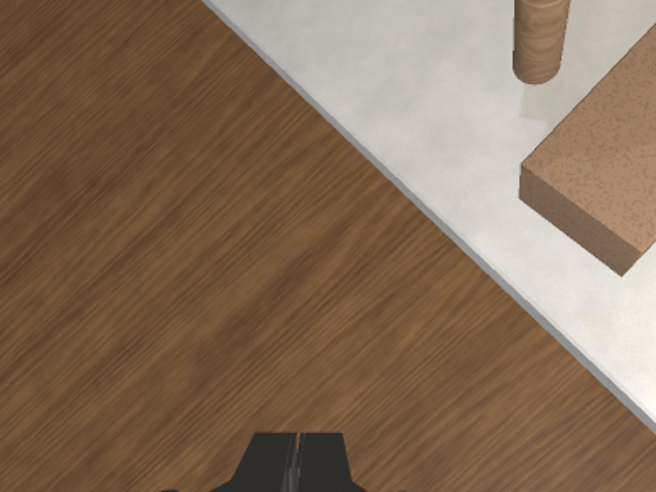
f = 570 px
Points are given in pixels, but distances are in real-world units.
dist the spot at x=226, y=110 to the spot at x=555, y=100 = 907 mm
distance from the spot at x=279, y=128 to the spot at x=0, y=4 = 850 mm
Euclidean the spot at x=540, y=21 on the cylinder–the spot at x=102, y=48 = 1222 mm
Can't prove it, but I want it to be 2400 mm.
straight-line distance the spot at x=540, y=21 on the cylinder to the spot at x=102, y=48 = 1222 mm
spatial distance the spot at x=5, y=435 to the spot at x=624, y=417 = 1057 mm
